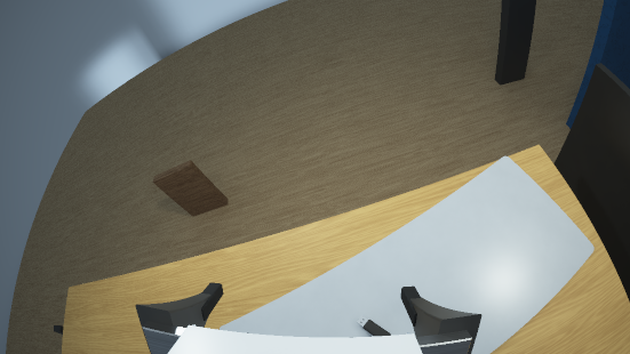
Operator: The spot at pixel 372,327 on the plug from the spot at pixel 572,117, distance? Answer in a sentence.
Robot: The distance is about 180.2 centimetres.
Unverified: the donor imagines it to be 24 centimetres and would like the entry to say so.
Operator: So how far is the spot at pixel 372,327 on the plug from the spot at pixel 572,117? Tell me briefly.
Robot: 180.2 centimetres
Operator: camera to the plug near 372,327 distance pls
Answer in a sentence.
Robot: It's 34.9 centimetres away.
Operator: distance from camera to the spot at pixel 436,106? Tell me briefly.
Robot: Close to 170.3 centimetres.
